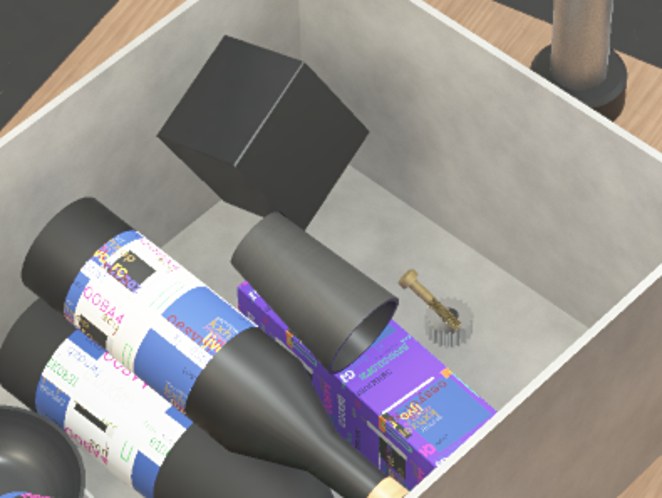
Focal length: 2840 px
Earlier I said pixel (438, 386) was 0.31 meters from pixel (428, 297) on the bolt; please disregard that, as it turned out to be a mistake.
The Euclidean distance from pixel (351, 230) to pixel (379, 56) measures 0.15 meters.
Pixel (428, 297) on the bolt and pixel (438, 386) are 0.11 meters apart.
